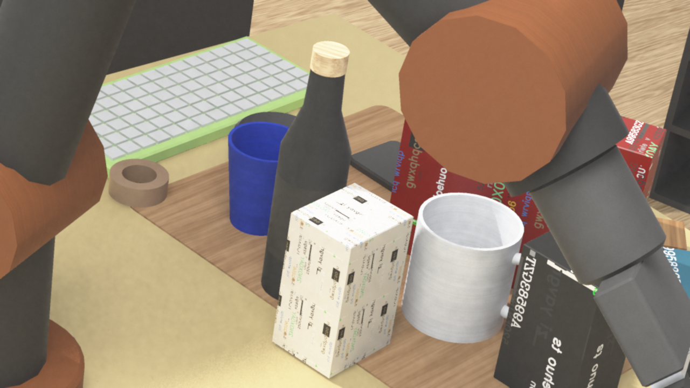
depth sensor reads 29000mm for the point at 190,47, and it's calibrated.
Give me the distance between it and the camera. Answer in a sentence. That 29000mm doesn't fit this picture. I'd estimate 2191mm.
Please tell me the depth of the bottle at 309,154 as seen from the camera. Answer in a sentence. I'd say 1530mm.
